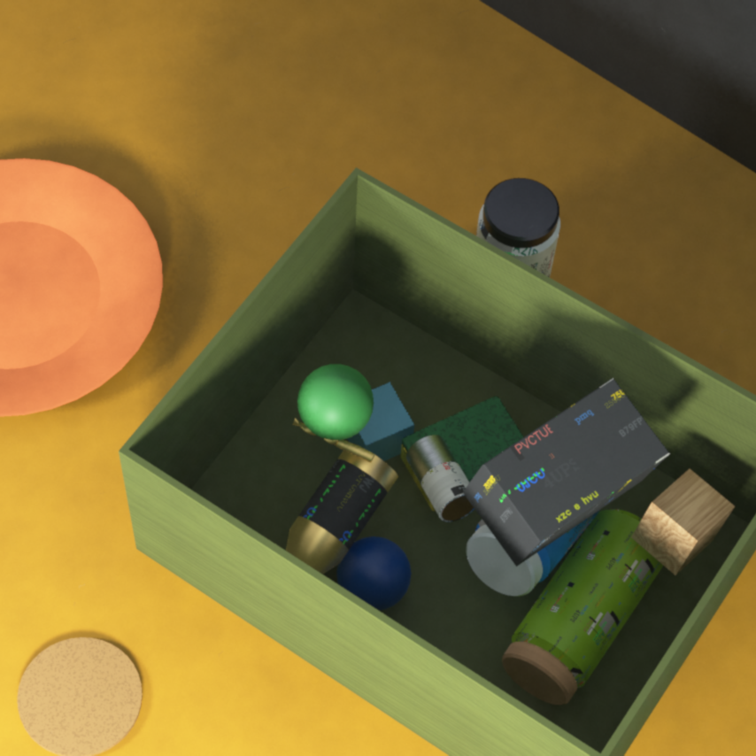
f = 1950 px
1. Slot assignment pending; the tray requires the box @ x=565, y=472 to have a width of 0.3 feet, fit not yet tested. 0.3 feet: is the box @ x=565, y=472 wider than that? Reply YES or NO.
NO
